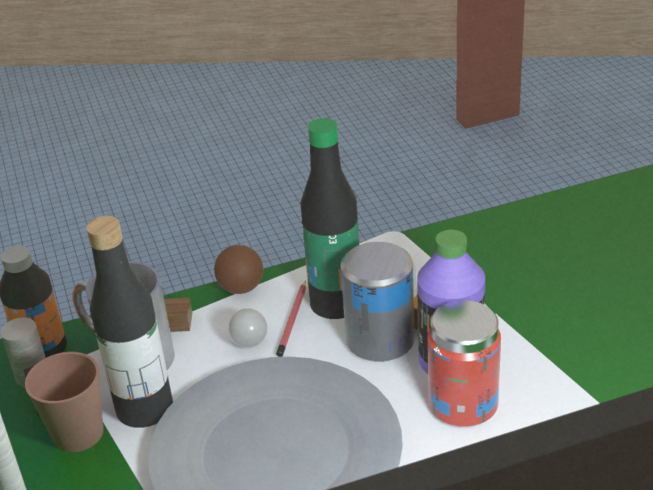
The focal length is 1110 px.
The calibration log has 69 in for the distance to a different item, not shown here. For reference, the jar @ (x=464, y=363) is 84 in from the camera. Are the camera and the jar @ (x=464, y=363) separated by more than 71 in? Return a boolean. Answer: True
